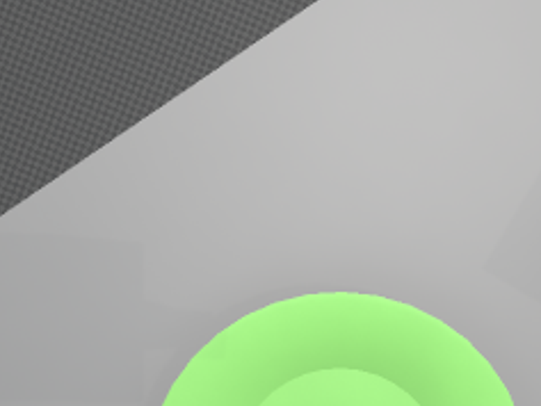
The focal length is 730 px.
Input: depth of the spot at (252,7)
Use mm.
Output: Maybe 1229 millimetres.
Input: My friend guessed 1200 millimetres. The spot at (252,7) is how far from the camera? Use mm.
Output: 1229 millimetres, roughly.
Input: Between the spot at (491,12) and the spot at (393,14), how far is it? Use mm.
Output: Approximately 39 millimetres.
